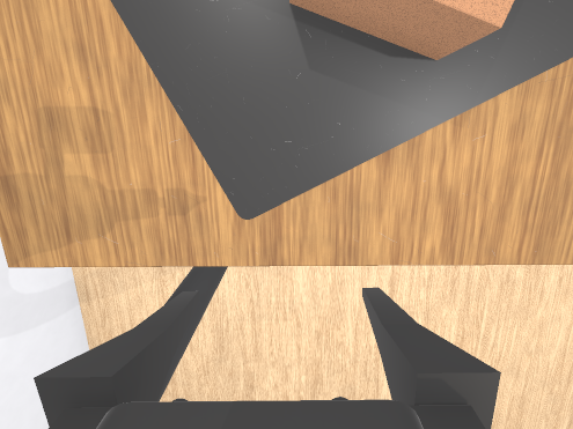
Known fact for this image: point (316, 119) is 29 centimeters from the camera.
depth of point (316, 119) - 29 centimeters
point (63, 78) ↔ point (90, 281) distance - 108.9 centimeters
